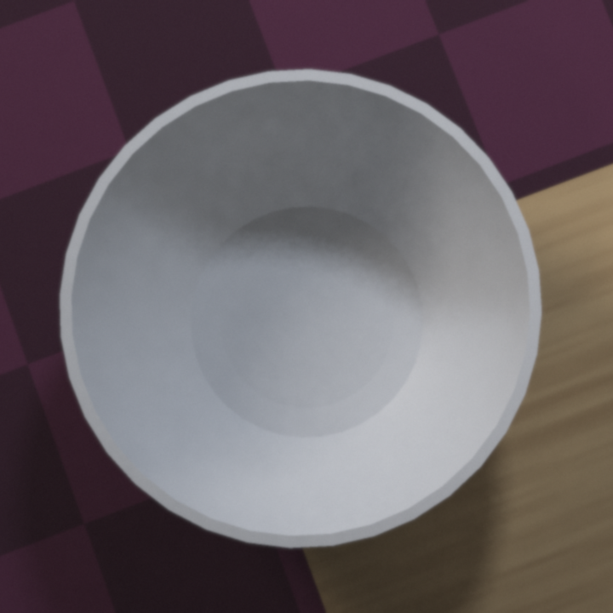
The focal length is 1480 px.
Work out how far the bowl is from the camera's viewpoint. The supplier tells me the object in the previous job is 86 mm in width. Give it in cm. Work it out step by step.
Actual size ≈ 12.3 cm
Edge pixels: (87, 201), (514, 415)
Apparent size = √((514 − 87)² + (415 − 201)²) = 478 px
Depth = focal length × actual size ÷ apparent size = 1480 × 12.3 ÷ 478 = 38.1 cm
